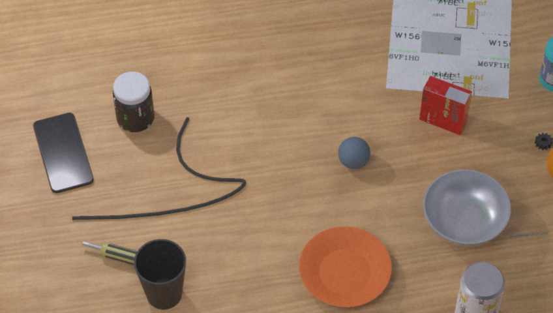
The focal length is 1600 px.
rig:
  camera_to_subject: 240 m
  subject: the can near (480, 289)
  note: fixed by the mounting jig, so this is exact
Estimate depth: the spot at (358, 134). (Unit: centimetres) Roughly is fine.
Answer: 270 cm
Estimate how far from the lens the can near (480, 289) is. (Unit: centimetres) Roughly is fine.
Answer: I think there's been a mix-up: it looks like 240 cm, not 240 m.
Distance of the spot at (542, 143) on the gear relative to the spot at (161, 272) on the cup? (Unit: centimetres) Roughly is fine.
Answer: 67 cm
